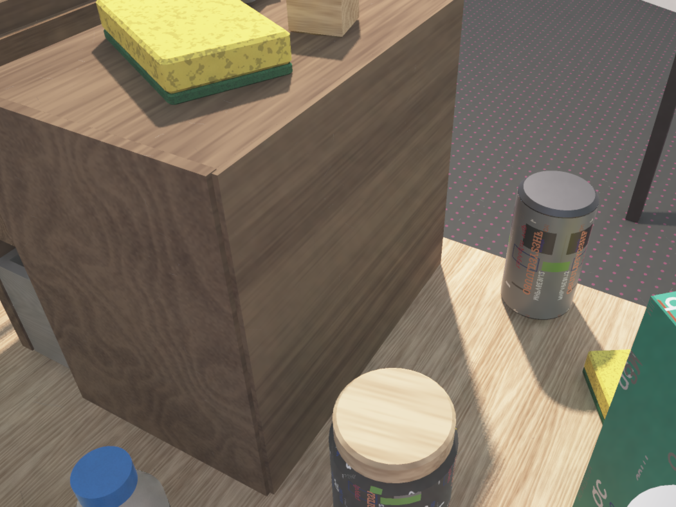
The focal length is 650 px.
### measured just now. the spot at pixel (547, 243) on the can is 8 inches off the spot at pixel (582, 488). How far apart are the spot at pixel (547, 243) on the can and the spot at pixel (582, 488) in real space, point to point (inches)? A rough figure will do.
Measured in 3D, the distance from the spot at pixel (547, 243) on the can to the spot at pixel (582, 488) is 8 inches.

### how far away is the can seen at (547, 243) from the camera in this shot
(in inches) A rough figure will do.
Measured from the camera, the can seen at (547, 243) is 21 inches away.

